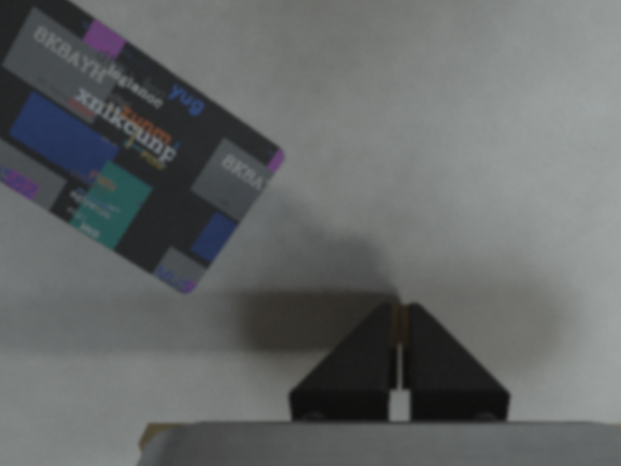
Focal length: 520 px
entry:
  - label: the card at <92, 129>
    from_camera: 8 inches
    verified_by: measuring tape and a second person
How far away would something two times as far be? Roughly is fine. 16 inches
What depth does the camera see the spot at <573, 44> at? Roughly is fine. 6 inches
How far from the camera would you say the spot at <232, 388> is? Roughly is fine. 9 inches
